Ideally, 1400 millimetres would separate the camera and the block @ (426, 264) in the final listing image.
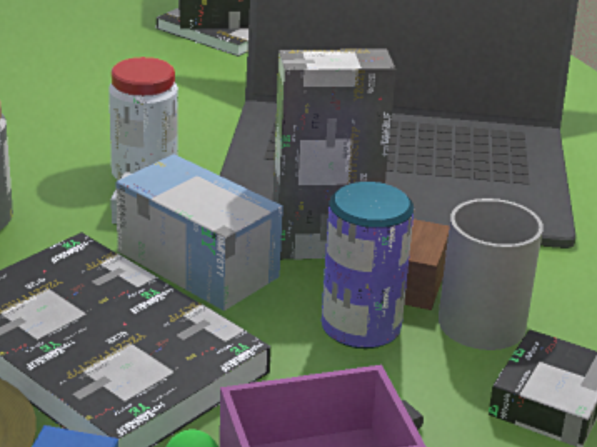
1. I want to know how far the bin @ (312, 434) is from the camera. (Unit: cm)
about 91.7 cm
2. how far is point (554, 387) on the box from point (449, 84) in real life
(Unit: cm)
about 48.2 cm
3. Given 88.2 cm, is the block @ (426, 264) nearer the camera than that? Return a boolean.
false
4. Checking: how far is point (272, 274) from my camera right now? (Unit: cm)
about 108.7 cm
